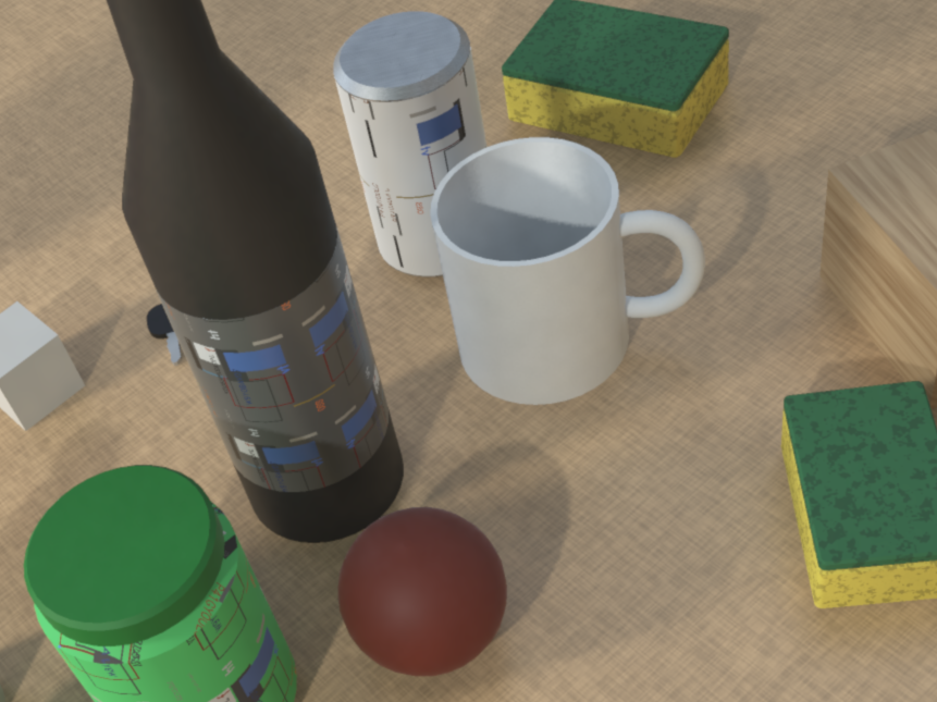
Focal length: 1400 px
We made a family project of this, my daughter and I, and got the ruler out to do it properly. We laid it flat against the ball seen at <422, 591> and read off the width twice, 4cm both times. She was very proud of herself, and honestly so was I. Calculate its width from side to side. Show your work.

Actual size = 4.0 cm (as stated)
So the width is 4.0 cm.
